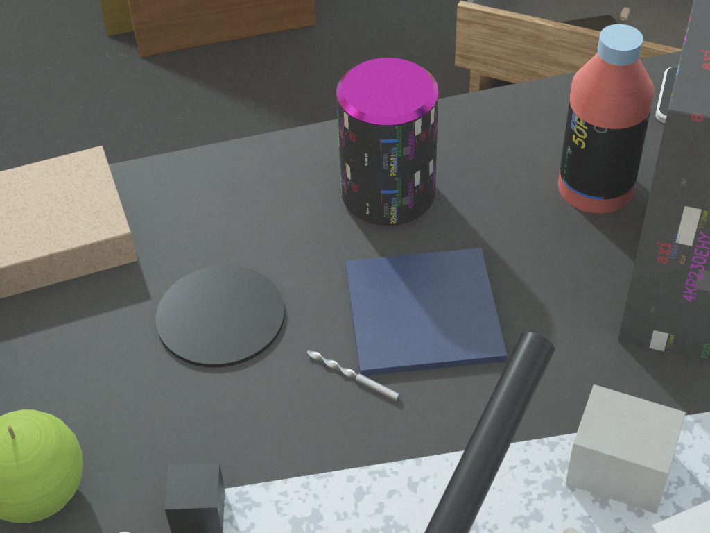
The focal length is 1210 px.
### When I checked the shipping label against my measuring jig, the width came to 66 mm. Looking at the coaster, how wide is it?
92 mm

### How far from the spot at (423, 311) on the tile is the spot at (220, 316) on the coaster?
147 mm

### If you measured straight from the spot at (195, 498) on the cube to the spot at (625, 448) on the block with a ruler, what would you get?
264 mm

